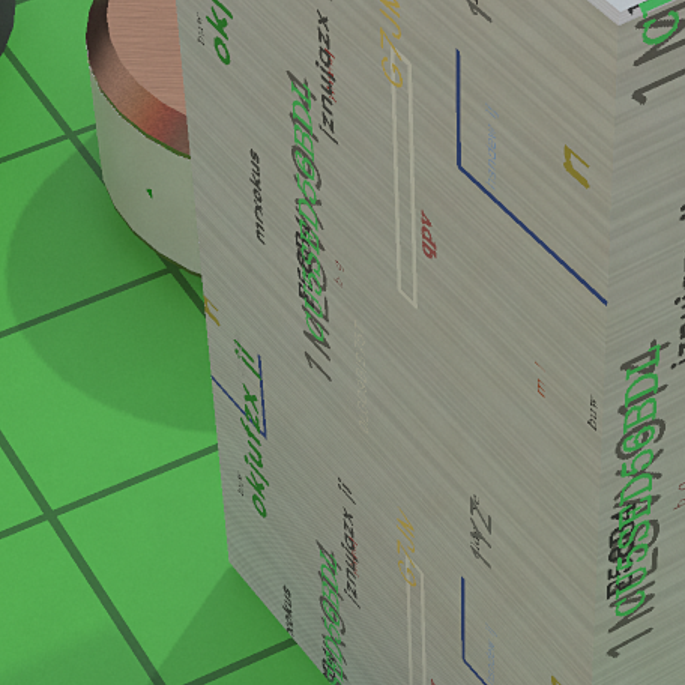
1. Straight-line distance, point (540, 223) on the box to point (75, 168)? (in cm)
The distance is about 21.9 centimeters.
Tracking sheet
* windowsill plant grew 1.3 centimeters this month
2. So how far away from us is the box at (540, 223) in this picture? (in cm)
Depth: 29.6 centimeters.
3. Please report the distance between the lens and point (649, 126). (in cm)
Roughly 27.8 centimeters.
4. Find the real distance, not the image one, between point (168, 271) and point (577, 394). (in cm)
Roughly 18.7 centimeters in a straight line.
